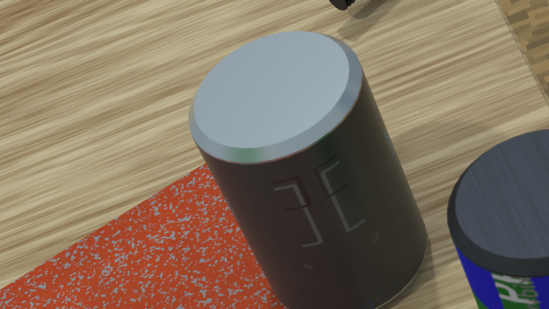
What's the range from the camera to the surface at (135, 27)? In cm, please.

87.2

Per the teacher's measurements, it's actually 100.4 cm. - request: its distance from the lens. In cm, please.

100.4

